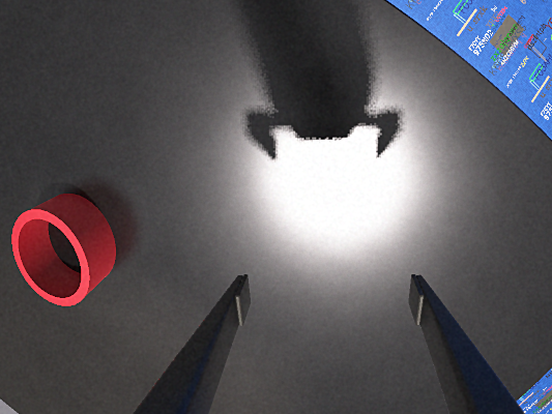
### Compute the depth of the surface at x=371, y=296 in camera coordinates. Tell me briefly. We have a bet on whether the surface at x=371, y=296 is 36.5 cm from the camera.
Looks like 31.9 cm.

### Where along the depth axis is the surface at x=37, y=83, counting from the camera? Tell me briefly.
Roughly 30 cm from the viewpoint.

